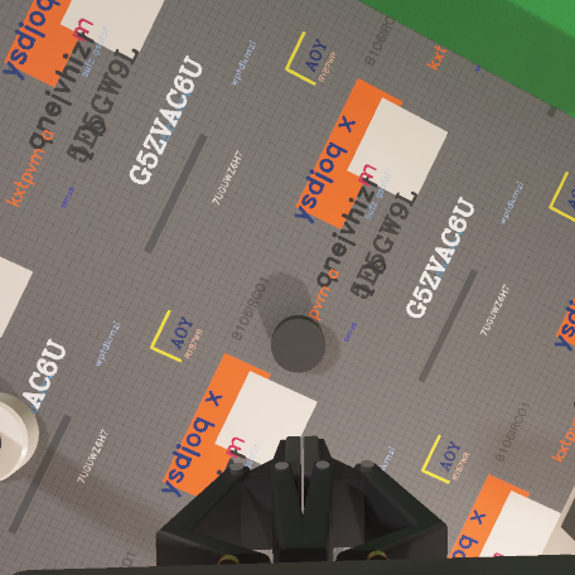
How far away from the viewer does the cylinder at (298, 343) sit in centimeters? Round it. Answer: 40 centimeters
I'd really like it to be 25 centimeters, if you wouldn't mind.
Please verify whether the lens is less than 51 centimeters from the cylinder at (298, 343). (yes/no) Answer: Yes
